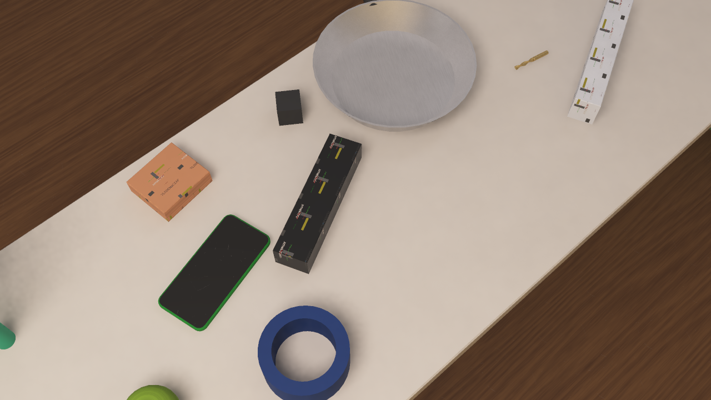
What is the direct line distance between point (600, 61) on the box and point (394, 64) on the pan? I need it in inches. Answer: 11.9
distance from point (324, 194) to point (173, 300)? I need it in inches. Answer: 9.3
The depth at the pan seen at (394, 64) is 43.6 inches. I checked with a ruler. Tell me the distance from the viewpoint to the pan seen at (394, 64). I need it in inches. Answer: 43.6
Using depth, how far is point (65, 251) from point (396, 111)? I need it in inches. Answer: 19.7
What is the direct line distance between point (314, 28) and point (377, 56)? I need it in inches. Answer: 44.9
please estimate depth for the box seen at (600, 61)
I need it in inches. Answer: 41.6
